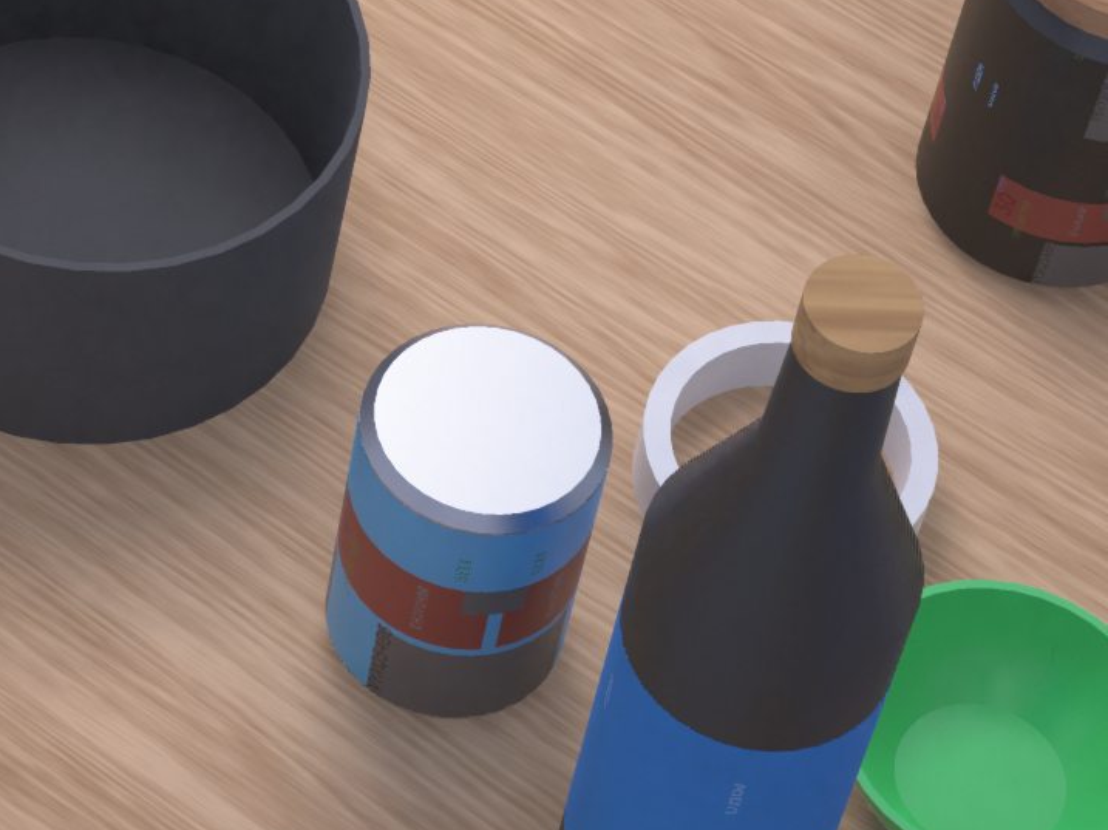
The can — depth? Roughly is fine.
The can sits about 1.3 m away.

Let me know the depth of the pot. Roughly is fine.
1.6 m.

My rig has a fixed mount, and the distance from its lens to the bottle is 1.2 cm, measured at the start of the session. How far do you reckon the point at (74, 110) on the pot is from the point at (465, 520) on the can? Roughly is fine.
Close to 0.3 m.

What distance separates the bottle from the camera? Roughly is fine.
About 1.2 m, going by the photo. Is 1.2 cm a typo?

